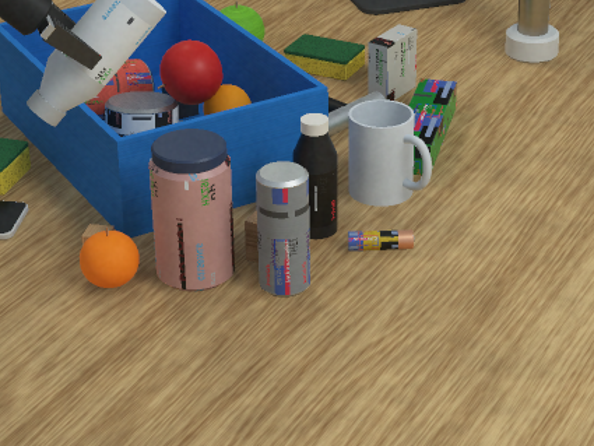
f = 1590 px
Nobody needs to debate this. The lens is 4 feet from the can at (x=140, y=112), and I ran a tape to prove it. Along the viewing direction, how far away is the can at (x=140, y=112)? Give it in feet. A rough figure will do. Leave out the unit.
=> 4
